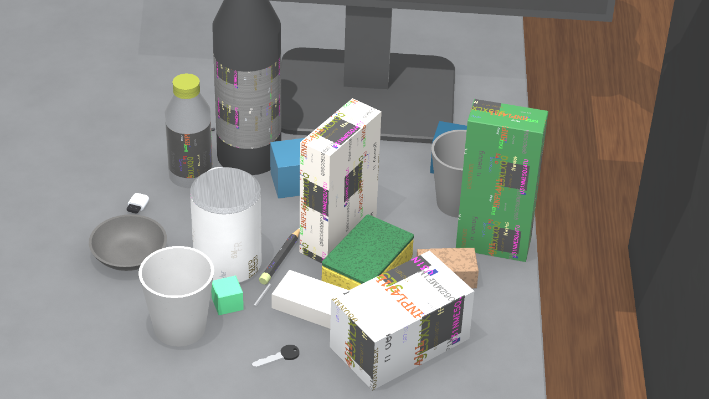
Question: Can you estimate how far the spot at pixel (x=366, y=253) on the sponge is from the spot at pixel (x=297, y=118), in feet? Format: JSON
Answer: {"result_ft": 0.9}

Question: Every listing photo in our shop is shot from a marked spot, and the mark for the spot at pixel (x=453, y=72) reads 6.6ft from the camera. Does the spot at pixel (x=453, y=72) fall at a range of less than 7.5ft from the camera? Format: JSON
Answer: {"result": true}

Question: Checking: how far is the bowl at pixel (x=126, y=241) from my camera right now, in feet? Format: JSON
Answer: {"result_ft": 5.8}

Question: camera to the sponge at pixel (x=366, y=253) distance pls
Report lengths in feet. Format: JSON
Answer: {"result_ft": 5.6}

